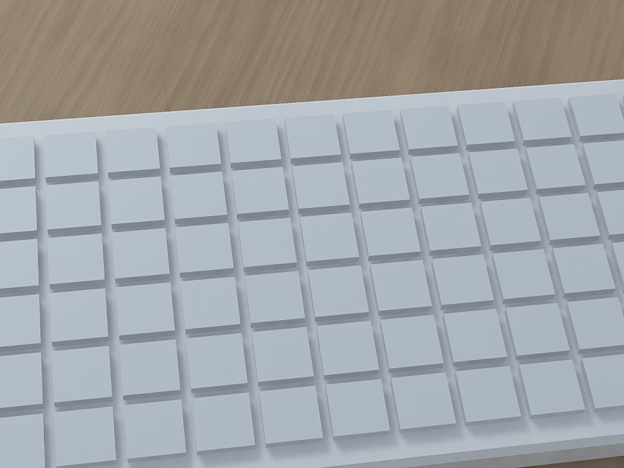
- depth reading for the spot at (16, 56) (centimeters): 46
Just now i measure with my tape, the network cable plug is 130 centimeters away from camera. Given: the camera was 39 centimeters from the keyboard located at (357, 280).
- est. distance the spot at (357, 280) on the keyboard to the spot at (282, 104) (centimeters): 7
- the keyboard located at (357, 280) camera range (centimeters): 39
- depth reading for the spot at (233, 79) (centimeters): 45
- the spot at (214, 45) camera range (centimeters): 45
